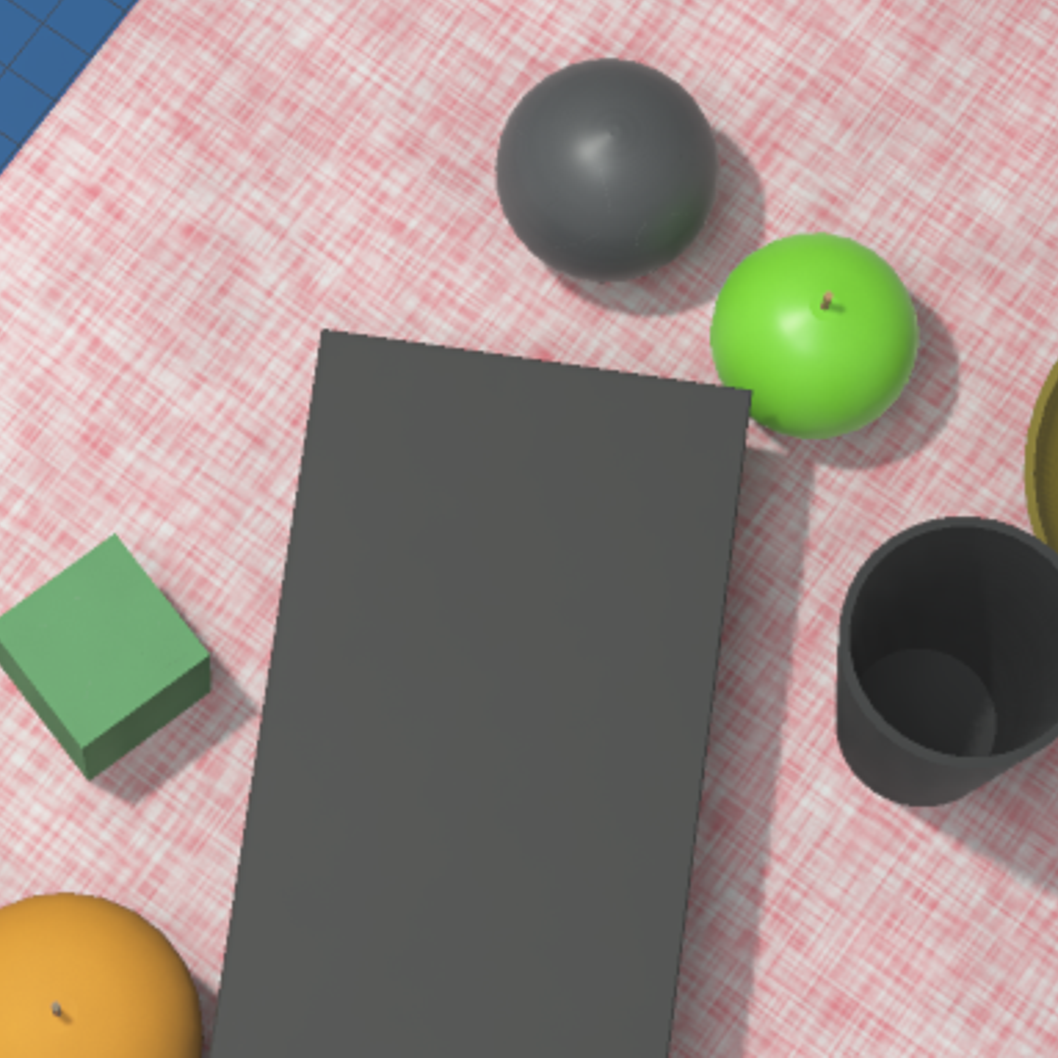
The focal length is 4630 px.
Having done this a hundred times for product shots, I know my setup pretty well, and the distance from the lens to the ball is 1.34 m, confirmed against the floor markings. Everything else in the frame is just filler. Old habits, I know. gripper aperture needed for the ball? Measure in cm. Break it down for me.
Depth ~ 134.0 cm (from the question)
Edges: (528, 249), (684, 93)
Span in pixels = sqrt((684 - 528)**2 + (249 - 93)**2) = 221 px
True span = depth * span in pixels / focal length = 134.0 * 221 / 4630 = 6.4 cm
